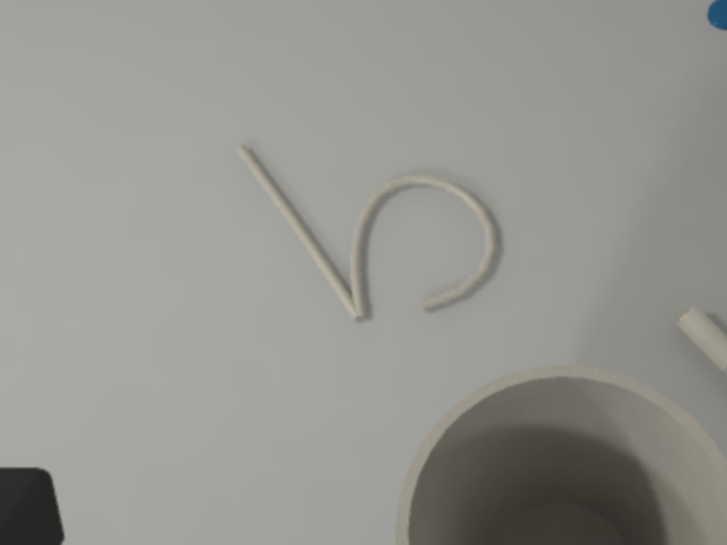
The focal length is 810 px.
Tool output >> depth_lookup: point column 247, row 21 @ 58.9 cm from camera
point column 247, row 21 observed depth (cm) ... 58.9
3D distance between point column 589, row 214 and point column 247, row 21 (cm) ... 28.5
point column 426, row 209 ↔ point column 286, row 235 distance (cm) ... 8.8
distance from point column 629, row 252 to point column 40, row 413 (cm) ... 35.6
